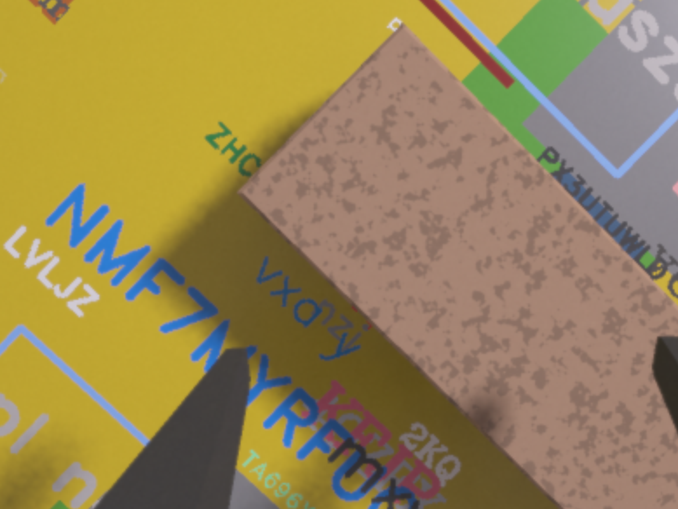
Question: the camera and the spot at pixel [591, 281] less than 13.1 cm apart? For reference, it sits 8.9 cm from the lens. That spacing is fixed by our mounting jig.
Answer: Yes

